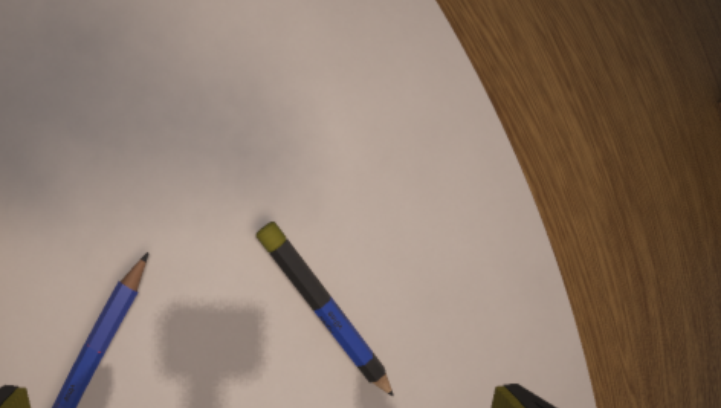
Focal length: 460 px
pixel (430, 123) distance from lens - 252 millimetres.
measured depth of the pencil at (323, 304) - 207 millimetres.
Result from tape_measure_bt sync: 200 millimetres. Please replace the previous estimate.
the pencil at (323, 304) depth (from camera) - 200 millimetres.
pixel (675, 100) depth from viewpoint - 1442 millimetres.
